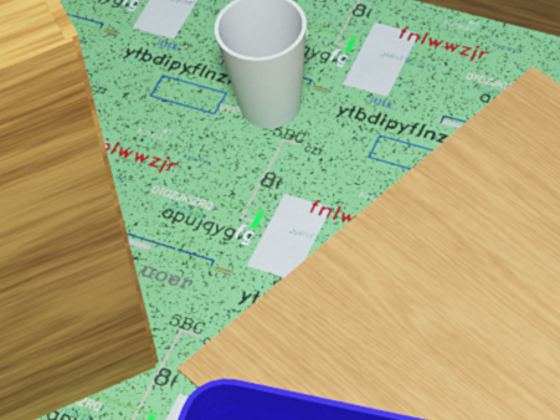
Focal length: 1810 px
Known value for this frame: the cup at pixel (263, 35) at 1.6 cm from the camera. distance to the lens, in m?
1.6 cm can't be right. It looks like about 1.61 metres.
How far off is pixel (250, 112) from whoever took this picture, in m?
Pixel (250, 112) sits about 1.6 metres away.
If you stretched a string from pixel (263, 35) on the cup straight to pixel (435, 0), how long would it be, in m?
Straight line: 1.32 metres.
